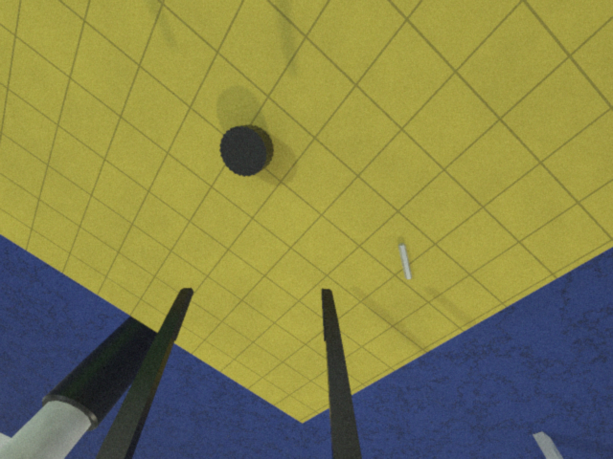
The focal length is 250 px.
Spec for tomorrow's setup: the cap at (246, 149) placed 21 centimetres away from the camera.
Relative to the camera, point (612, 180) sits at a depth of 16.6 centimetres.
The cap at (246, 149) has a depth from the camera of 17.2 centimetres.
